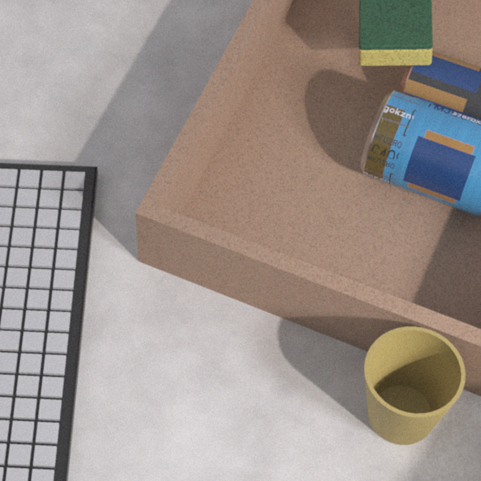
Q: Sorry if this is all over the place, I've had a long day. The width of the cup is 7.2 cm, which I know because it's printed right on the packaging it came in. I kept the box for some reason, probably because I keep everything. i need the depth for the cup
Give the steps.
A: Actual span: about 7.2 cm (given)
Edges: (368, 350), (445, 414)
Apparent span = sqrt((445 - 368)^2 + (414 - 350)^2) = 100 px
Focal length: about 1430 px
Depth = focal length * actual span / apparent span = 1430 * 7.2 / 100 = 103.0 cm
